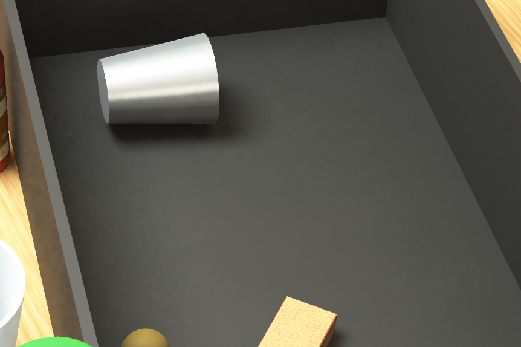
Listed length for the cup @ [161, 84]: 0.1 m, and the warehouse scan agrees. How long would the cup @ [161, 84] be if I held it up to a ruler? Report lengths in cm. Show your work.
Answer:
True span ≈ 10.0 cm, as given
There's nothing to calculate: the length is 10.0 cm.
